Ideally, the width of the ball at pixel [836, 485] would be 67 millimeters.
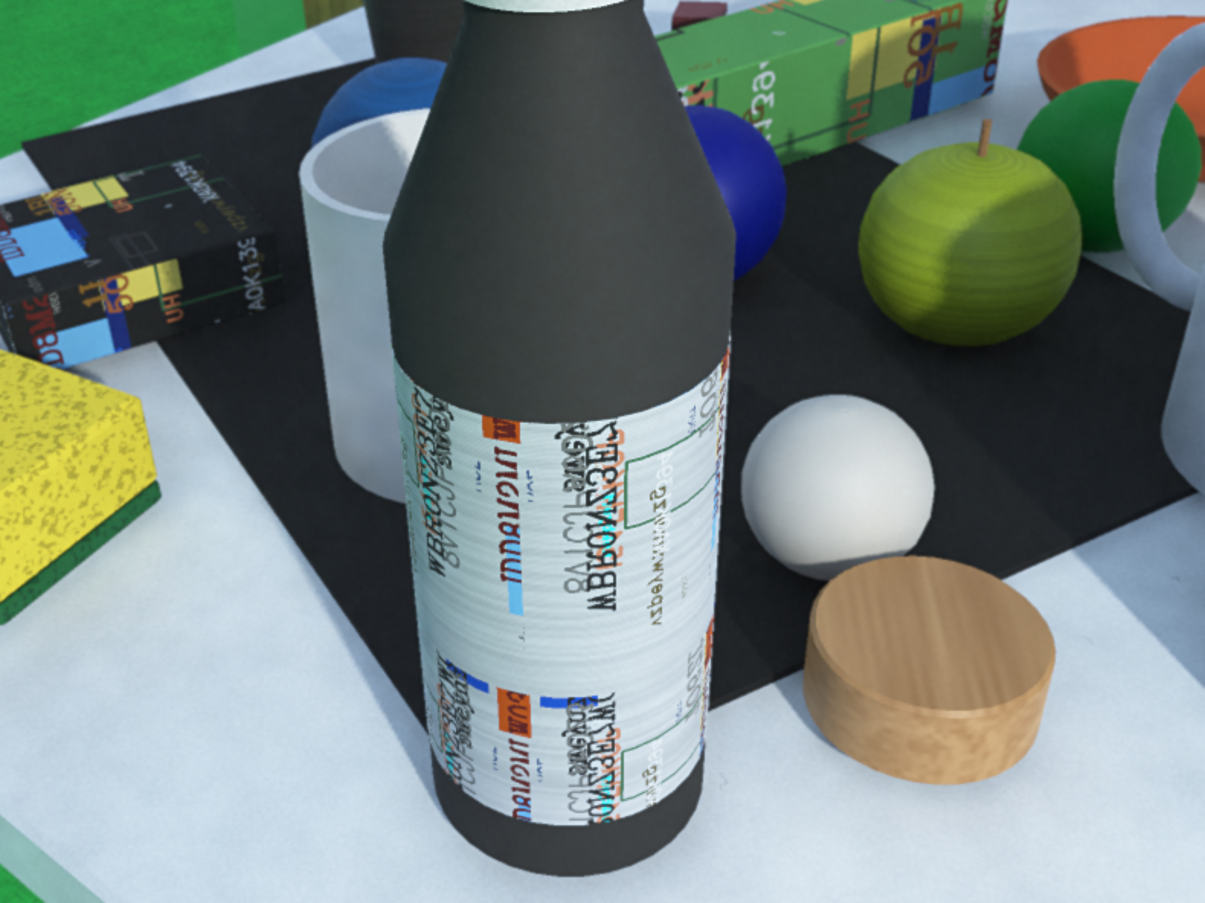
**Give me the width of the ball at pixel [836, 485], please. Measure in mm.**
41 millimeters

